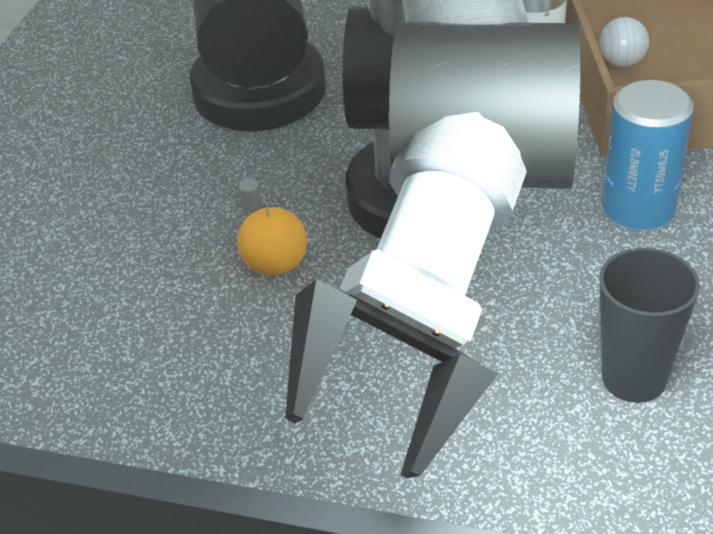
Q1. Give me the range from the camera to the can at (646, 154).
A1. 975 mm

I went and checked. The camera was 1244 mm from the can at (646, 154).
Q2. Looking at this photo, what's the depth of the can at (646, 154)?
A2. 1244 mm

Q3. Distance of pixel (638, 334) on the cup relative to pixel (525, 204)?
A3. 343 mm

